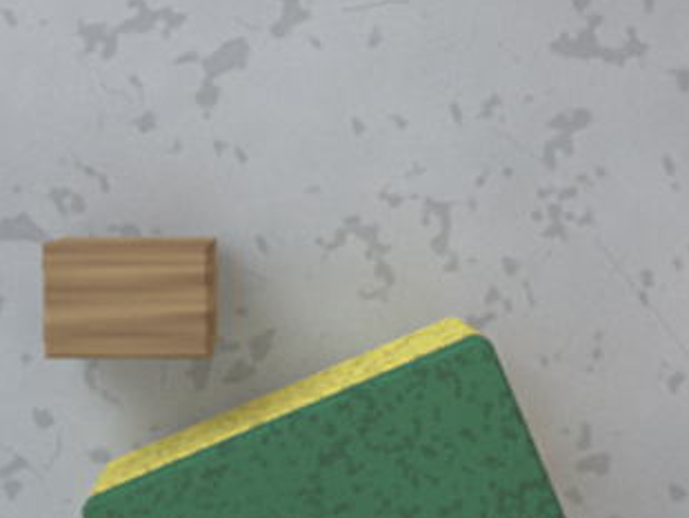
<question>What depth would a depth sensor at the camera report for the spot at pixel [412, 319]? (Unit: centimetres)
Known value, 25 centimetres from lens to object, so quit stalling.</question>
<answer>25 centimetres</answer>
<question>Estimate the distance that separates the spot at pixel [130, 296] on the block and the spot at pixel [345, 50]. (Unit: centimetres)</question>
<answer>7.6 centimetres</answer>
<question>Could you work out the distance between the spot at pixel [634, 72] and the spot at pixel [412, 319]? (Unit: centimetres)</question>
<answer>7.6 centimetres</answer>
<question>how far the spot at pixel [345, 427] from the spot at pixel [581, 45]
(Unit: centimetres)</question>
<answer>10.4 centimetres</answer>
